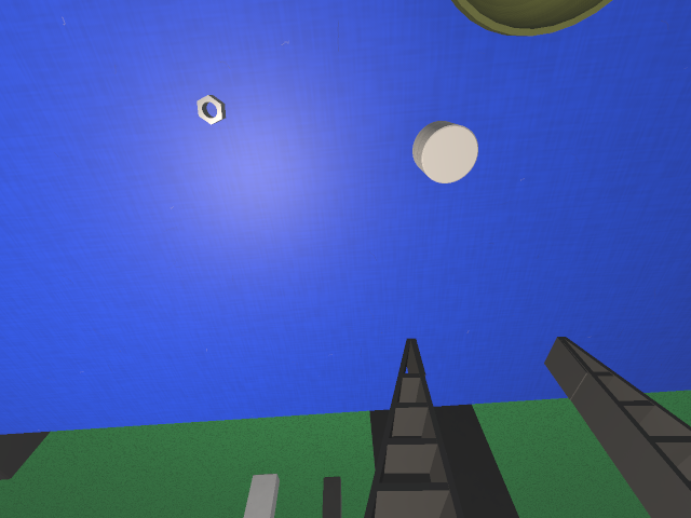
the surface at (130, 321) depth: 12.1 inches.
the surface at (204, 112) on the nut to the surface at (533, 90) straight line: 9.2 inches.
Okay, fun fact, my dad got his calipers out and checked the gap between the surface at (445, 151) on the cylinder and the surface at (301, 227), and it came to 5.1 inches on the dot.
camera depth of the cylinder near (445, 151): 7.9 inches.
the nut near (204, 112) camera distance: 8.2 inches.
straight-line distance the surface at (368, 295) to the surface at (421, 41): 8.2 inches.
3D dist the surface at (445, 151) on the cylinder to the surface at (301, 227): 5.1 inches.
